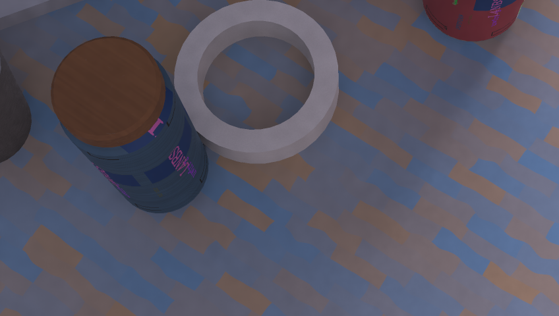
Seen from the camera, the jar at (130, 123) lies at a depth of 43 cm.
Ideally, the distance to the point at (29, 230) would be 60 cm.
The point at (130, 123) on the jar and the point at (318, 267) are 18 cm apart.
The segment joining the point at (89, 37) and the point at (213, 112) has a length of 11 cm.
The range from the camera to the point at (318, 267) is 55 cm.
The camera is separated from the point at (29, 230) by 58 cm.
